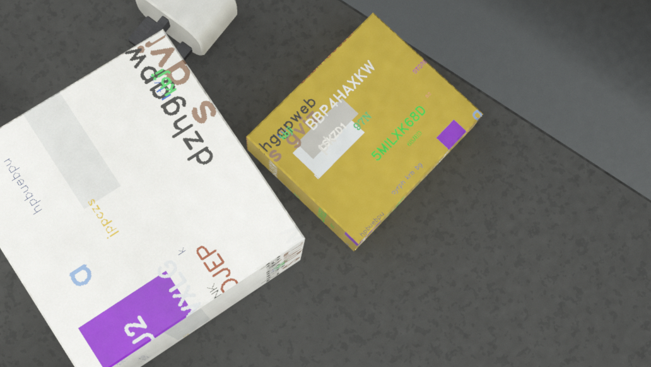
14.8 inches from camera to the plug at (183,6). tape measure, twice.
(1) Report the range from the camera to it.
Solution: 14.8 inches
